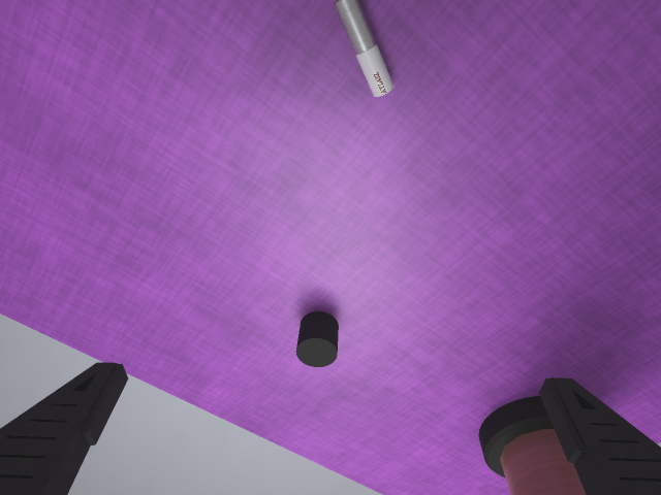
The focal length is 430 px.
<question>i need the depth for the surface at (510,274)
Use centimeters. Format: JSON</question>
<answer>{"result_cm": 26.6}</answer>
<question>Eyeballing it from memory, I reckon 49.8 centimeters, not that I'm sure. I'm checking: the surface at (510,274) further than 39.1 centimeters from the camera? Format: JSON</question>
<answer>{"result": false}</answer>
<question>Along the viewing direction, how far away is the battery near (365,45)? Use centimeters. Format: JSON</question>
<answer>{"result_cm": 18.9}</answer>
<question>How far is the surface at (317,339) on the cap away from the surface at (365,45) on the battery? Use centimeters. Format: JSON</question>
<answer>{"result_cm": 16.9}</answer>
